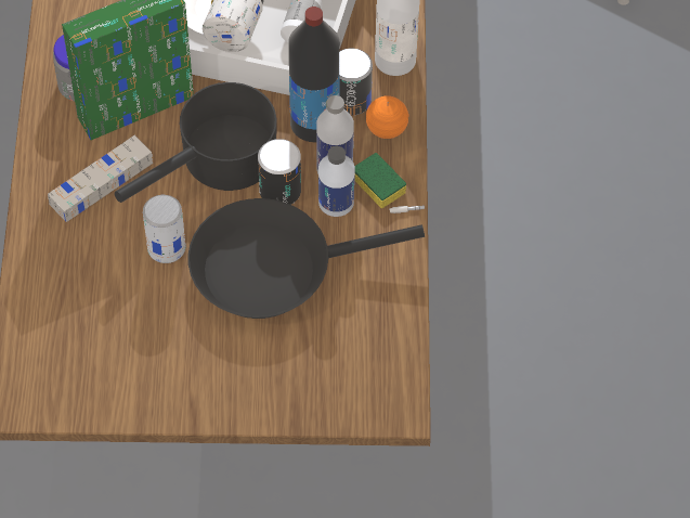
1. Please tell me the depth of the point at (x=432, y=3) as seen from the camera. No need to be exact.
4.8 meters
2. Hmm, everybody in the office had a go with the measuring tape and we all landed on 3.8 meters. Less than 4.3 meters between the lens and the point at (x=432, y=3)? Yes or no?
Yes
